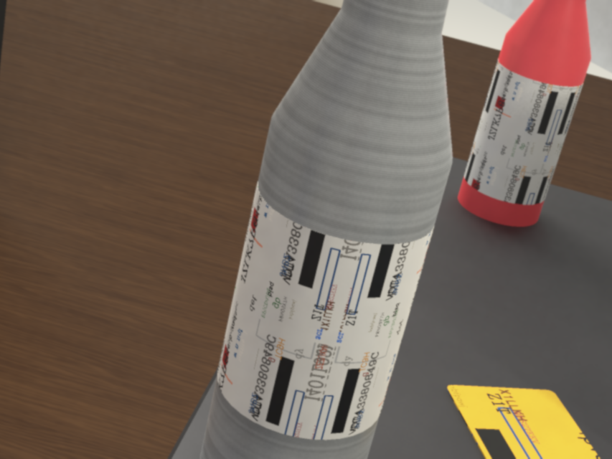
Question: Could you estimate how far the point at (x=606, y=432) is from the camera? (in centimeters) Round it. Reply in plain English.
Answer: The depth is 50 centimetres.

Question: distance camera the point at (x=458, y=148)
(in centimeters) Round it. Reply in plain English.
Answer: Roughly 361 centimetres.

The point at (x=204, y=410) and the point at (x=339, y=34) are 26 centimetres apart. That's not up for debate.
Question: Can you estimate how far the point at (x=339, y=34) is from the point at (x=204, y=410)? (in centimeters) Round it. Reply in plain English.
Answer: I get 26 centimetres.

